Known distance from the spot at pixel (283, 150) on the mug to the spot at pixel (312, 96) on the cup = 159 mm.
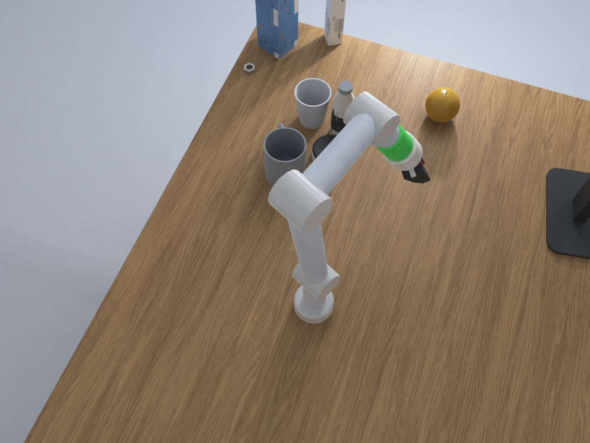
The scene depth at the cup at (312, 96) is 1499 mm.
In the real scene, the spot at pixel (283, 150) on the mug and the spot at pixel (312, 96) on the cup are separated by 159 mm, point to point.
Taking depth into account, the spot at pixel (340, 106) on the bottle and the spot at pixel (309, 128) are 136 mm apart.
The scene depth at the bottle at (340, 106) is 1391 mm.
